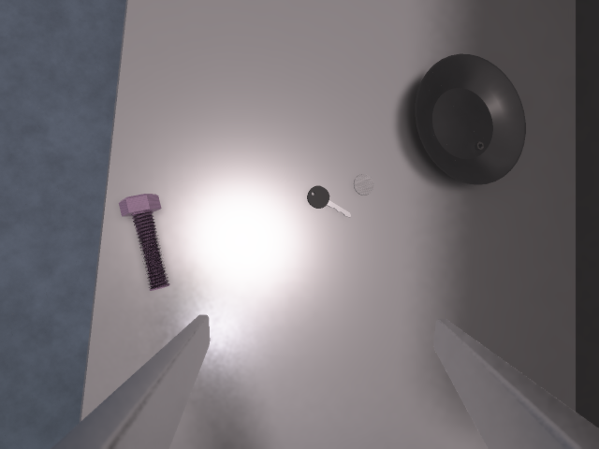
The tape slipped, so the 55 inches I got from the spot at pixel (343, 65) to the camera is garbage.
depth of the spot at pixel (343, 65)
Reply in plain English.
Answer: I'd estimate 17.2 inches.
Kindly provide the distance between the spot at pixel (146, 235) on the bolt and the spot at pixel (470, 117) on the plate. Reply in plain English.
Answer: It's about 16.5 inches.
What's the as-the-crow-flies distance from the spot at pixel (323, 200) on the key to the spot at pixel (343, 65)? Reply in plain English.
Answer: Roughly 6.6 inches.
